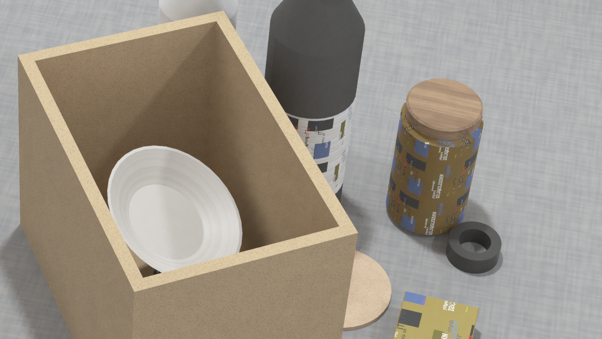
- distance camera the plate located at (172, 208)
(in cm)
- 186 centimeters.
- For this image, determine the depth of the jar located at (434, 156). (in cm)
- 192 centimeters.
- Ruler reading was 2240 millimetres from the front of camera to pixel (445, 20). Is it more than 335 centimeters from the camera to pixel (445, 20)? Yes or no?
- No.
